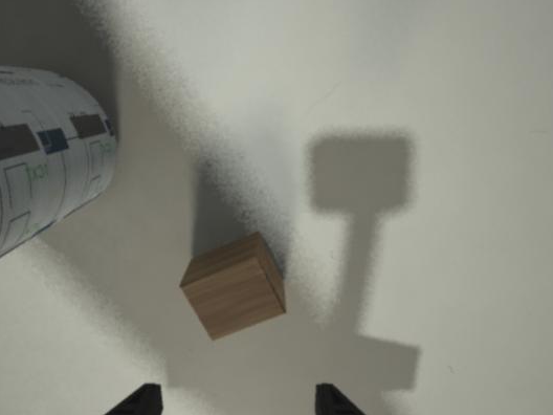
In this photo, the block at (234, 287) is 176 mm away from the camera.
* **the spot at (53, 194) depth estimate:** 129 mm
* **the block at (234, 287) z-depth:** 176 mm
